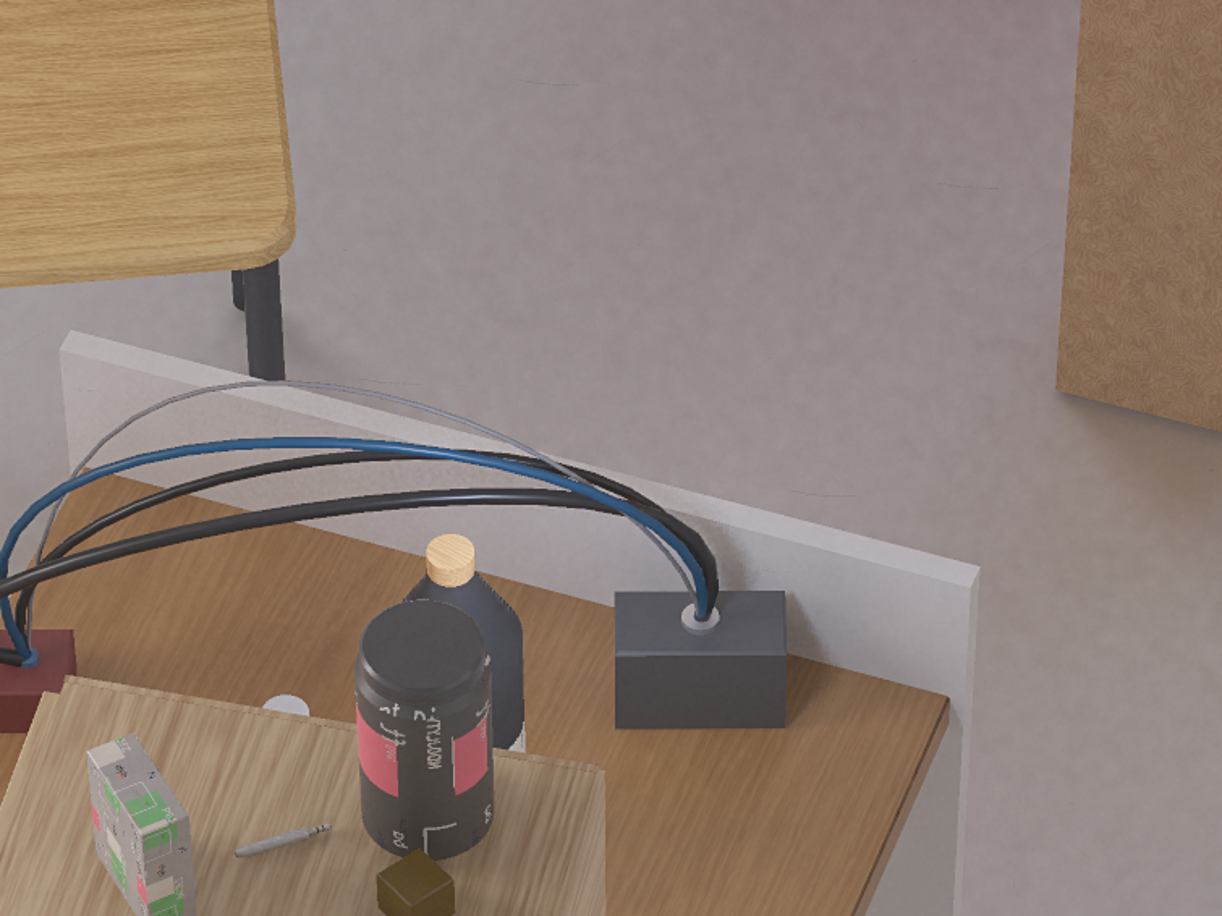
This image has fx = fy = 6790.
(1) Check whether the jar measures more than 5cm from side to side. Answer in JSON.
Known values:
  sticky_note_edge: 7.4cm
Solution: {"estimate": true}
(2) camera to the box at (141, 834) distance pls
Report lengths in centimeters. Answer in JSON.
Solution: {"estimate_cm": 366}
